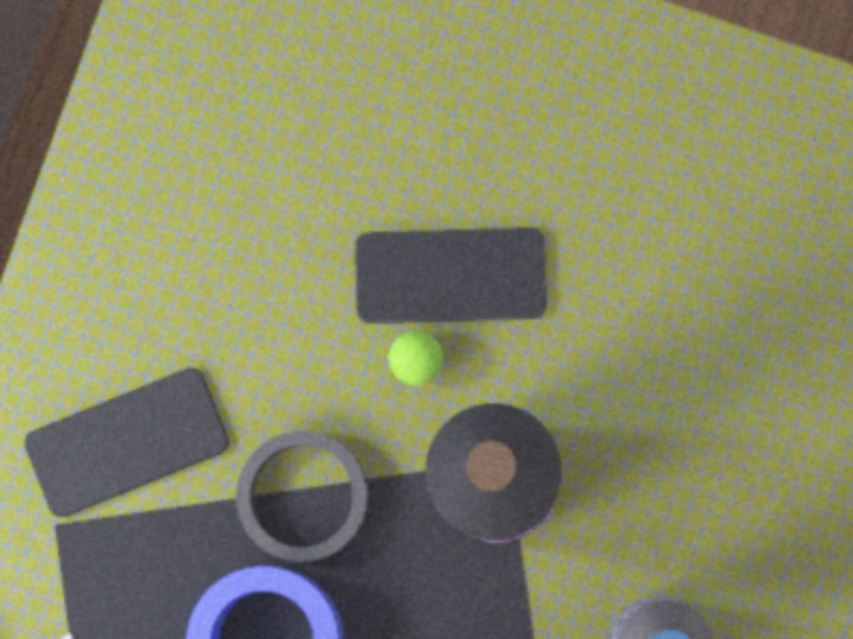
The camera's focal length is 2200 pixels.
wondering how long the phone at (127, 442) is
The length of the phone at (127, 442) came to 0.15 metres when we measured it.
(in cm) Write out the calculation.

Physical size: about 15.0 cm (as stated)
So the length is 15.0 cm.
